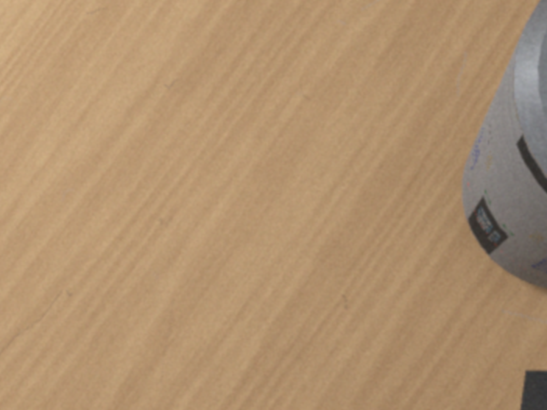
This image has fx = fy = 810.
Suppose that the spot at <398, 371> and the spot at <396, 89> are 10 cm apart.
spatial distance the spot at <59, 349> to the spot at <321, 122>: 12.7 cm
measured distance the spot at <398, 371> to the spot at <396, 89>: 10 cm
